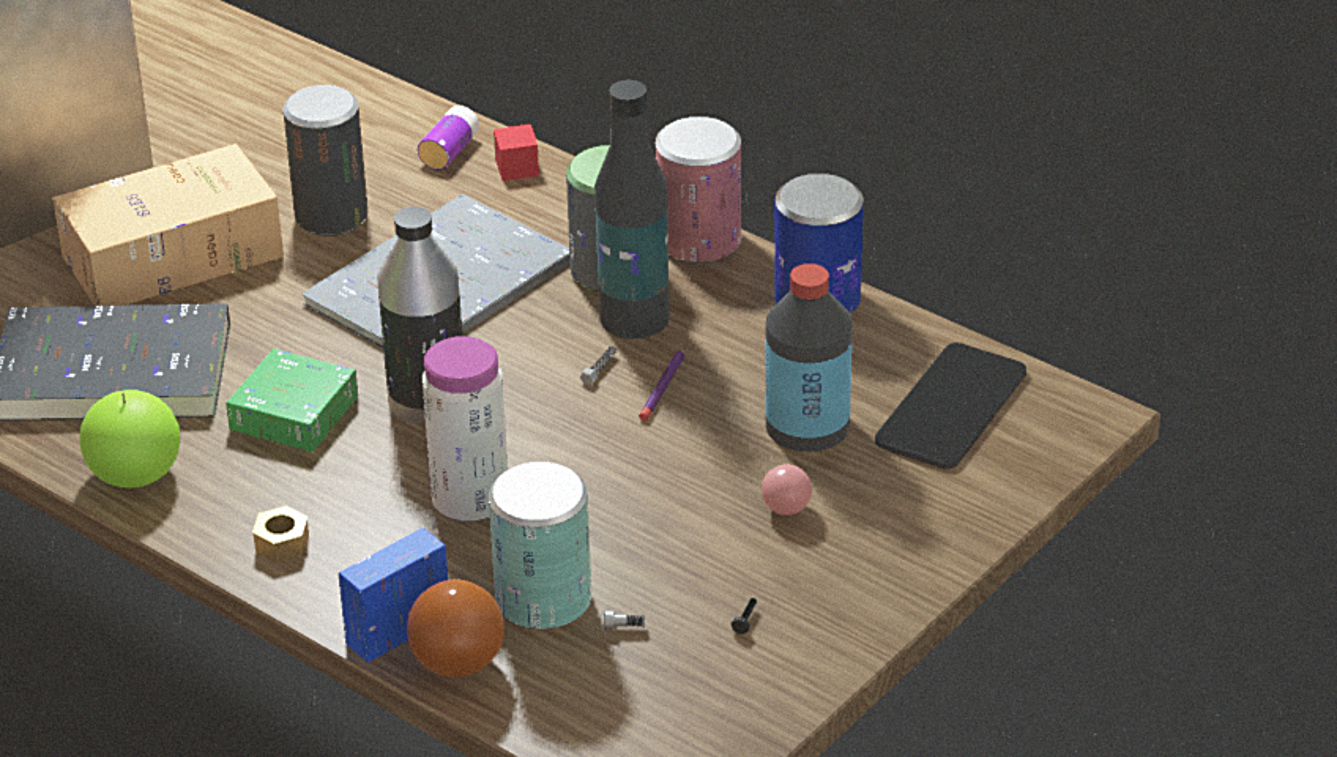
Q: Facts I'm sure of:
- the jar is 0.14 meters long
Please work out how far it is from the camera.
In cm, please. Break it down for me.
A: Physical size ≈ 14.0 cm (your figure)
Endpoints: (459, 336), (472, 520)
Size in pixels = sqrt((472 - 459)^2 + (520 - 336)^2) = 184 px
Focal length ≈ 3180 px
Distance = focal length * physical size / size in pixels = 3180 * 14.0 / 184 = 242.0 cm
